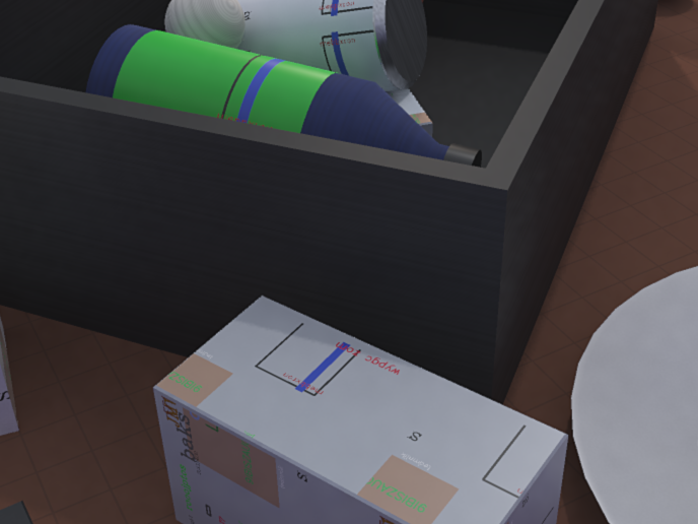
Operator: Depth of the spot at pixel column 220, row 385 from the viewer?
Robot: 36 cm
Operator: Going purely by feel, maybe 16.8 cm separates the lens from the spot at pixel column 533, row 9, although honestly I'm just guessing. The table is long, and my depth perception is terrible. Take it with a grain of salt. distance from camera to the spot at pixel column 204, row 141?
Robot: 39.6 cm
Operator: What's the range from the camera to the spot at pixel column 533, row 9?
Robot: 73.7 cm
